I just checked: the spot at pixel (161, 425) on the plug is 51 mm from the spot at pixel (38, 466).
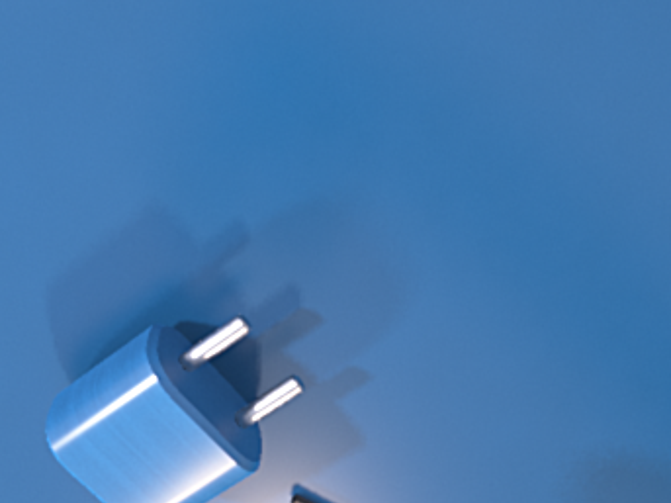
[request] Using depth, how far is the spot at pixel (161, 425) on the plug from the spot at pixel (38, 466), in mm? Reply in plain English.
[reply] The vector from the spot at pixel (161, 425) on the plug to the spot at pixel (38, 466) has a length of 51 mm.
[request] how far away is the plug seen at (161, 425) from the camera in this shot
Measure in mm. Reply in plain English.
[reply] The camera is separated from the plug seen at (161, 425) by 159 mm.
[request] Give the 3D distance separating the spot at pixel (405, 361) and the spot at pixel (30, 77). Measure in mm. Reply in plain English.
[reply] Straight-line distance, the spot at pixel (405, 361) to the spot at pixel (30, 77): 98 mm.
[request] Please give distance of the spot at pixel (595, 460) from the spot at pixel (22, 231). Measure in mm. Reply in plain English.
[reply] Between the spot at pixel (595, 460) and the spot at pixel (22, 231), the distance is 142 mm.
